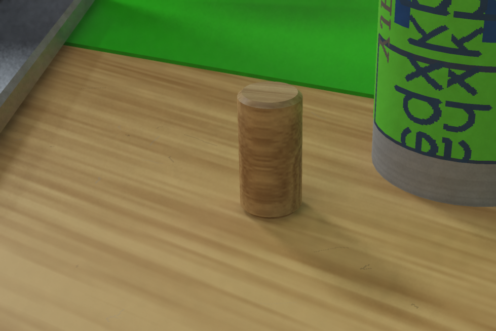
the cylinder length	4.1 centimetres
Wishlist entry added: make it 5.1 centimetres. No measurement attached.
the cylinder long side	4.1 centimetres
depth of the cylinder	25 centimetres
